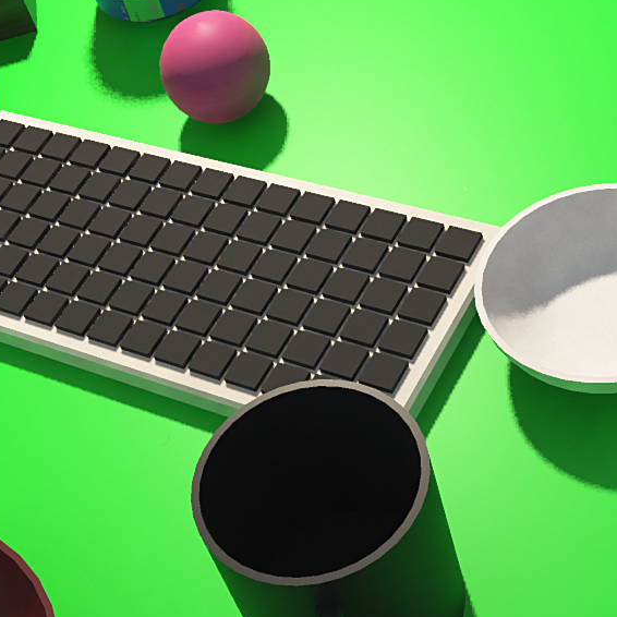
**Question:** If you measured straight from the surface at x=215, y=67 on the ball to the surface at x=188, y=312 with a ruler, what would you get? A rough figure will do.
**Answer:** Roughly 0.14 m.

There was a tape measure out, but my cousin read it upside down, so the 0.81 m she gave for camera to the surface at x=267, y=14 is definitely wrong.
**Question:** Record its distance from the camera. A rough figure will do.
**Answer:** Roughly 0.83 m.

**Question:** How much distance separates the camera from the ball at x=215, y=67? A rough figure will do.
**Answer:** Roughly 0.74 m.

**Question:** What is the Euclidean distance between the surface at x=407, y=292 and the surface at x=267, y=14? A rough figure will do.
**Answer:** Roughly 0.24 m.

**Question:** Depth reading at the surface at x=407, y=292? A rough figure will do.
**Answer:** Roughly 0.66 m.

